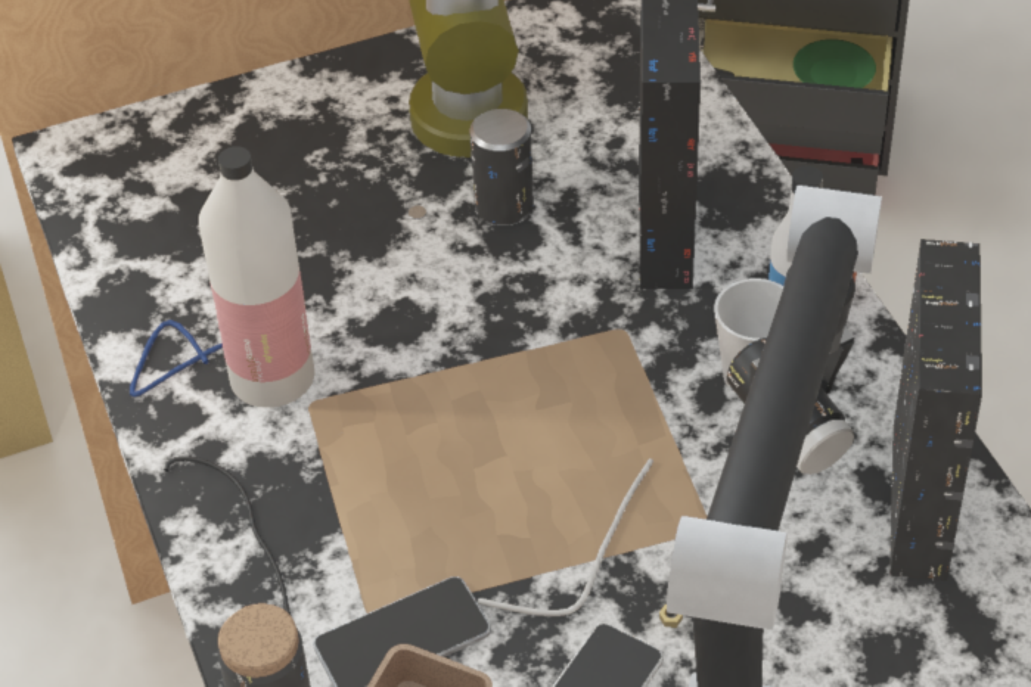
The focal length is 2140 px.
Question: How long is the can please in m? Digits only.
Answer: 0.13

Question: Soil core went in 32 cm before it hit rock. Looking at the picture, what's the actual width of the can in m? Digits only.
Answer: 0.06

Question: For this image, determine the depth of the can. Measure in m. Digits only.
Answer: 2.3

